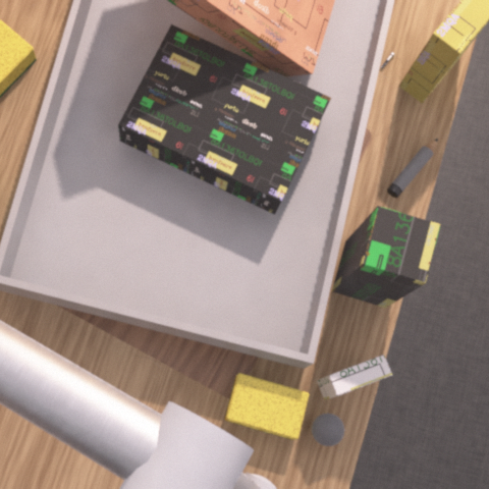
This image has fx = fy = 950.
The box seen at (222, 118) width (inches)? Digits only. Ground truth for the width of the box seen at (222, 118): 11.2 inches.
11.2
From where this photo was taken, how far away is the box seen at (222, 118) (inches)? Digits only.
59.6
